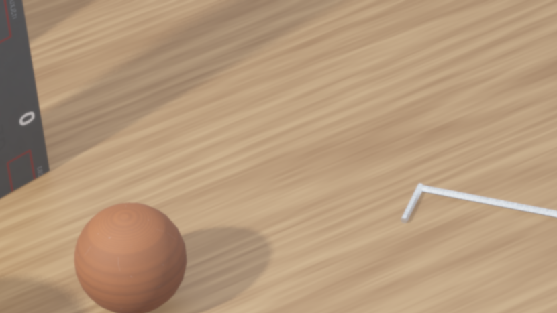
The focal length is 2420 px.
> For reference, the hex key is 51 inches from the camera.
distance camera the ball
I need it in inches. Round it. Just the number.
47
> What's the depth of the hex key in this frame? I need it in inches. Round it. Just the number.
51
